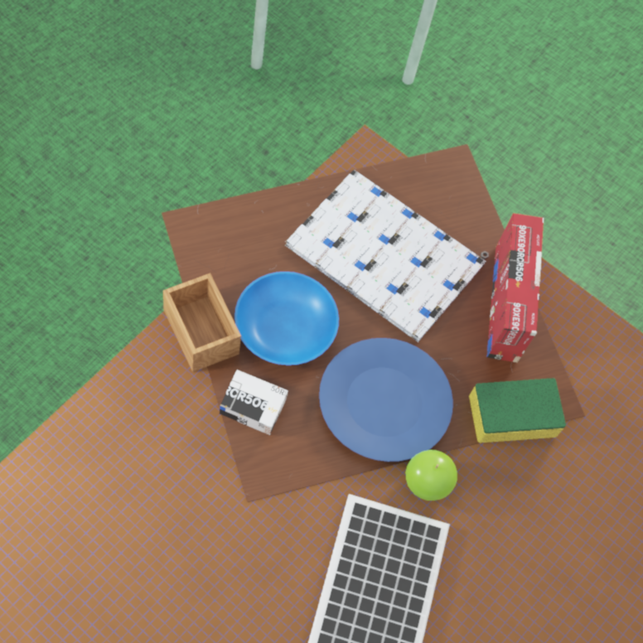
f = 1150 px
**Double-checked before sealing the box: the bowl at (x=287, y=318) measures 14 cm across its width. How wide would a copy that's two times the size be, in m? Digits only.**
0.28

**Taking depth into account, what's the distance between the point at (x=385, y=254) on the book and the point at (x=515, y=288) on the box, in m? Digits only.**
0.2

